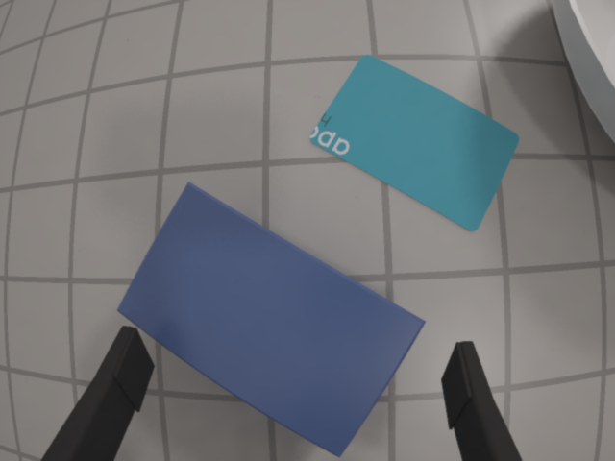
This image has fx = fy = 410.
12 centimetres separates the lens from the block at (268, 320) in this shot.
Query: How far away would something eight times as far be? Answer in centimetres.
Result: 96 cm
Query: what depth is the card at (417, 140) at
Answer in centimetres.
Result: 17.4 cm
